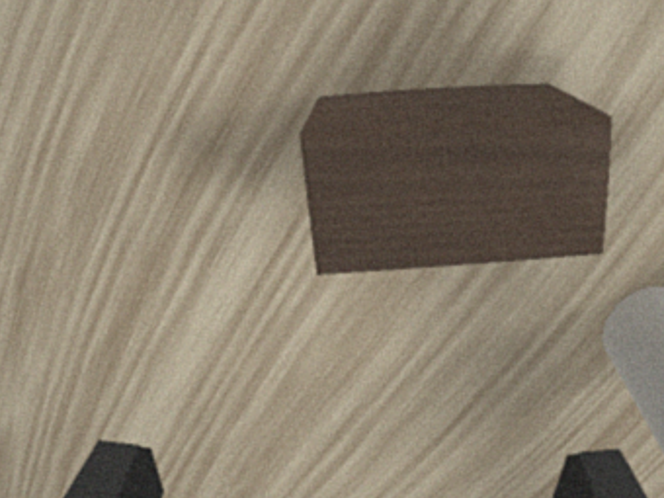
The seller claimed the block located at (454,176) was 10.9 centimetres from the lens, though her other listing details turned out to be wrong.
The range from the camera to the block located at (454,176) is 13 centimetres.
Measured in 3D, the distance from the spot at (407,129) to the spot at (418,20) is 6 centimetres.
